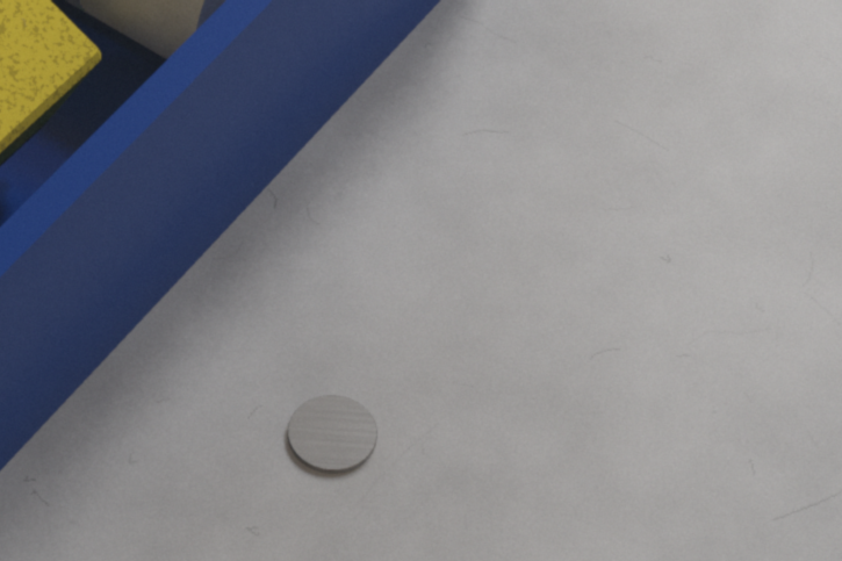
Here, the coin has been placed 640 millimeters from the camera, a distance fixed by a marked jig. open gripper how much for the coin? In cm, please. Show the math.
Depth: about 64.0 cm (from the question)
Opposite edges: (288, 434), (376, 434)
Span in the image = 376 - 288 = 88 px
Focal length: about 2610 px
Physical span = depth * span in the image / focal length = 64.0 * 88 / 2610 = 2.2 cm
